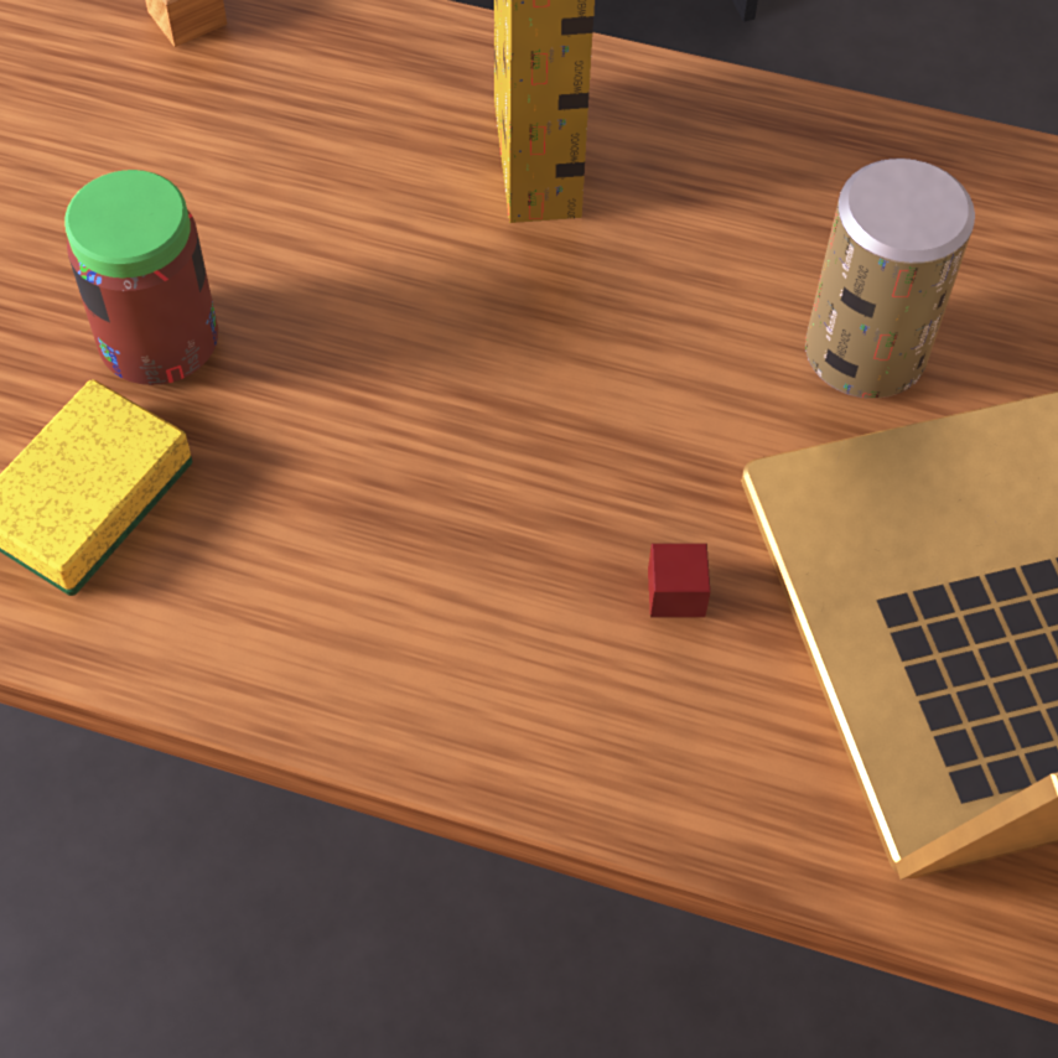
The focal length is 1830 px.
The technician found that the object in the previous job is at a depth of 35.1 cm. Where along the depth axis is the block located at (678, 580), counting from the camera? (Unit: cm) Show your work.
Actual size ≈ 3.0 cm
Endpoints: (648, 580), (709, 580)
Size in pixels = 709 - 648 = 61 px
Depth = focal length * actual size / size in pixels = 1830 * 3.0 / 61 = 90.0 cm
